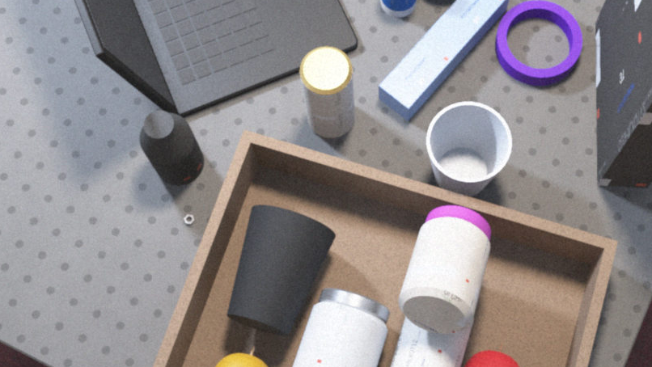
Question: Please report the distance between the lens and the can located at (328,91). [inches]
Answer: 40.7 inches

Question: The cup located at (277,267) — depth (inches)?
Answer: 40.5 inches

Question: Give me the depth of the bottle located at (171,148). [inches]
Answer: 41.9 inches

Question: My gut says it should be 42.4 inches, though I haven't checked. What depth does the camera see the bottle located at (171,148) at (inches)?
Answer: 41.9 inches

